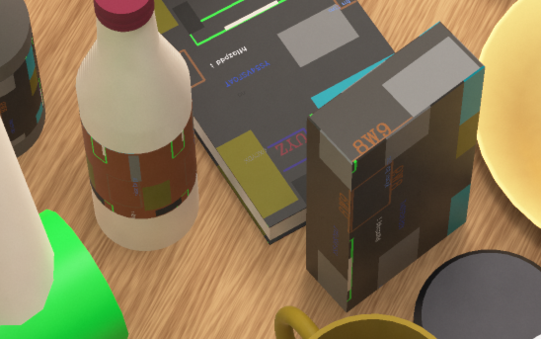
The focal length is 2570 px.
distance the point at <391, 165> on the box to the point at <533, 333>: 14.1 cm
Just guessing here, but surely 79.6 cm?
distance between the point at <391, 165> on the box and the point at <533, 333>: 14.1 cm
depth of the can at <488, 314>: 139.4 cm
